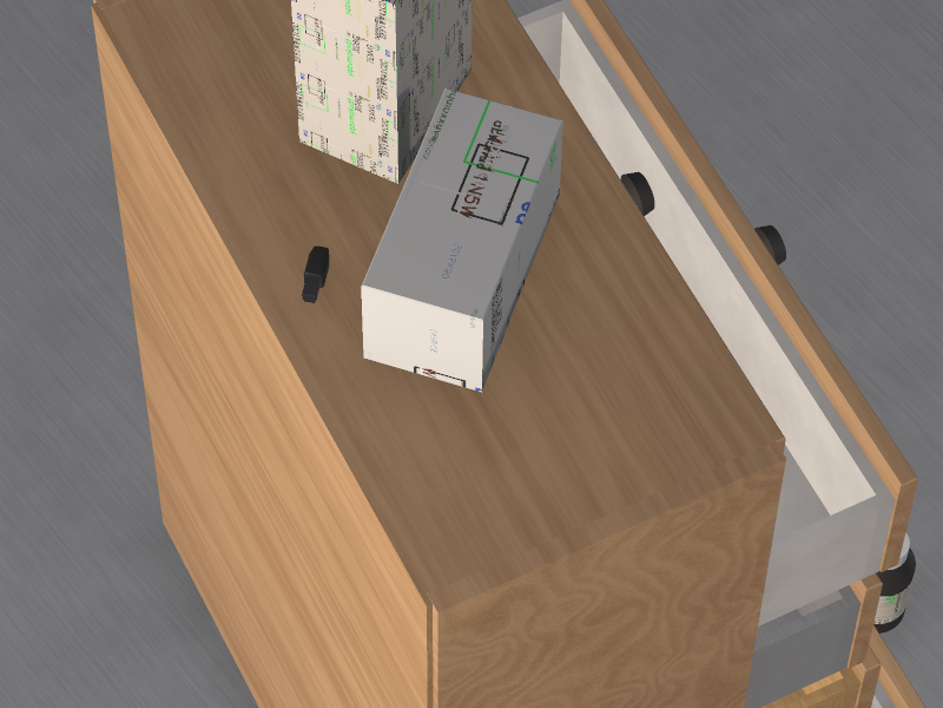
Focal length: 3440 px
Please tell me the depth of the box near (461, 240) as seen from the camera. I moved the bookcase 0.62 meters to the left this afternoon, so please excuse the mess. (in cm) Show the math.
Physical size ≈ 15.3 cm
Endpoints: (409, 370), (512, 108)
Apparent size = √((512 - 409)² + (370 - 108)²) = 282 px
Distance from the camera = focal length · physical size / apparent size = 3440 · 15.3 / 282 = 186.6 cm
